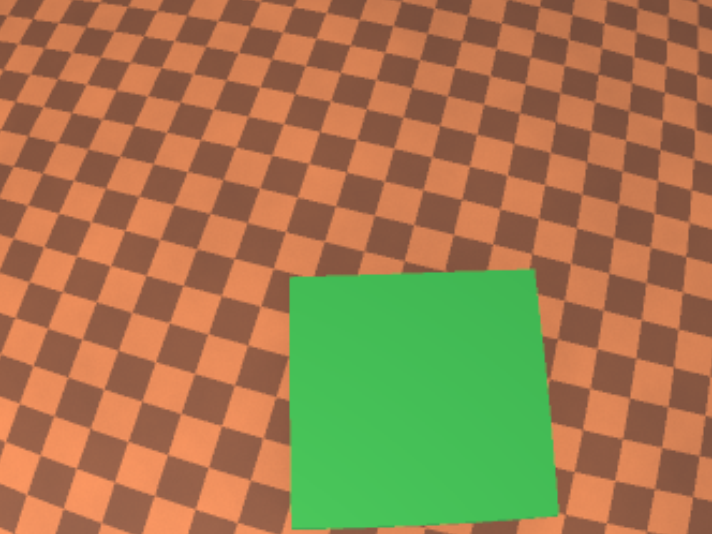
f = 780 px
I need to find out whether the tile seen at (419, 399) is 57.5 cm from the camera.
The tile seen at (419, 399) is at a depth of 27.8 cm.
